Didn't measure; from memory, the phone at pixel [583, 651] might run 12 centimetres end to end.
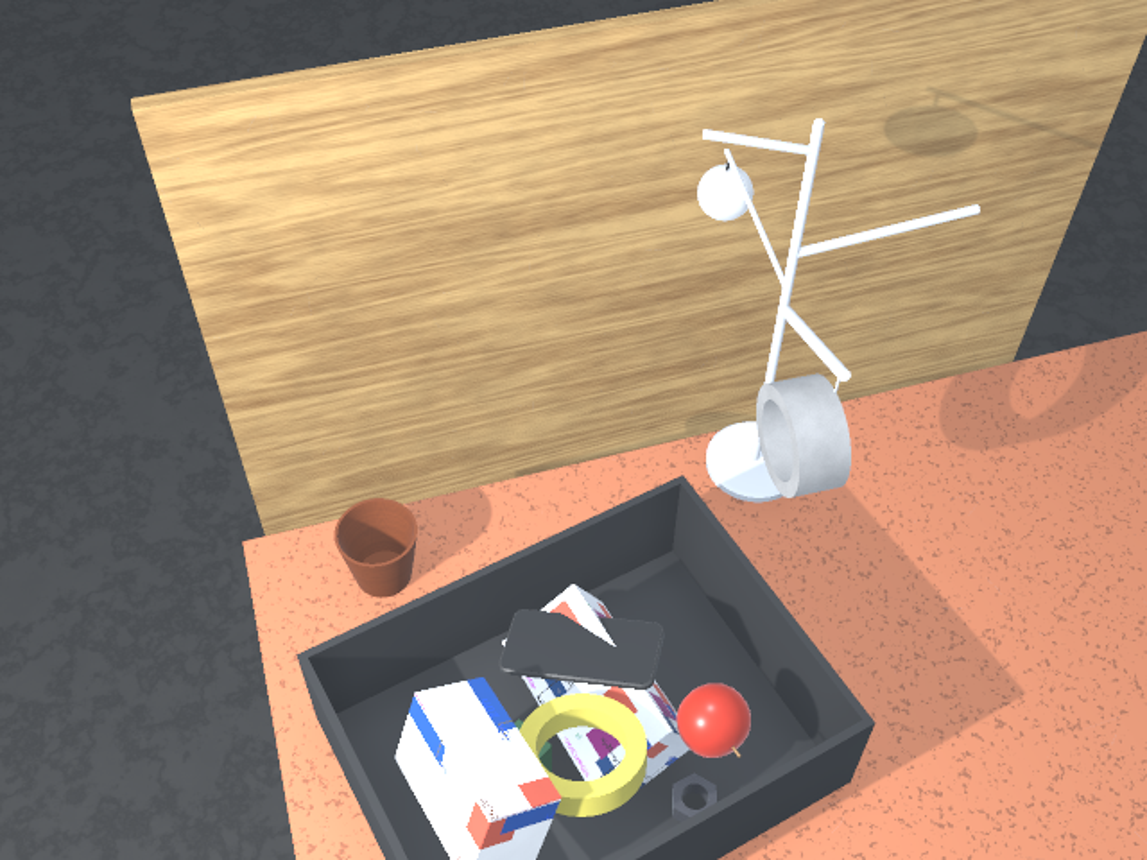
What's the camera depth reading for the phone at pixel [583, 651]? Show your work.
Physical size ~ 13.9 cm
Edges: (507, 640), (658, 657)
Apparent size = sqrt((658 - 507)**2 + (657 - 640)**2) = 152 px
Focal length ~ 1300 px
Depth = focal length * physical size / apparent size = 1300 * 13.9 / 152 = 118.9 cm
